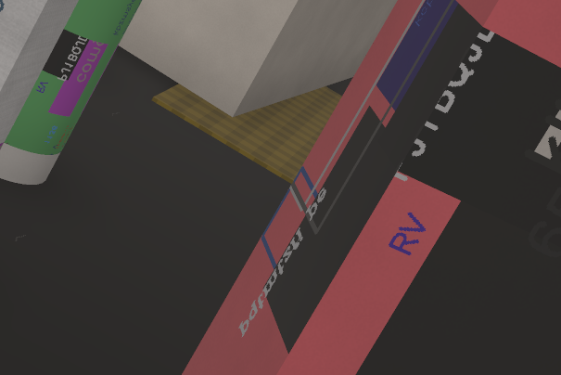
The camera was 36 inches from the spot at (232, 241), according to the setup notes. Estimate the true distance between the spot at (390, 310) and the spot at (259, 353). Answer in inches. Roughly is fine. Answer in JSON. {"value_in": 2}
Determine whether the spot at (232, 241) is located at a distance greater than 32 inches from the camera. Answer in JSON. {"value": true}
